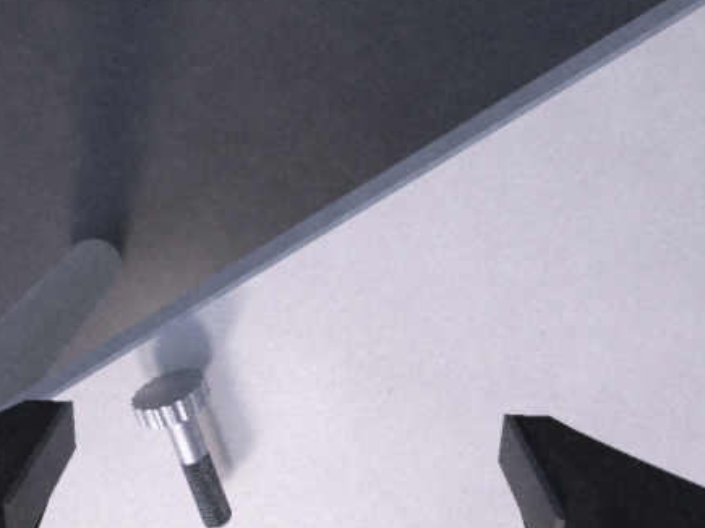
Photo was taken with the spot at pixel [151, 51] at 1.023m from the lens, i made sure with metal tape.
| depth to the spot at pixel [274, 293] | 0.26m. |
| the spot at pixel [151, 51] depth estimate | 1.023m. |
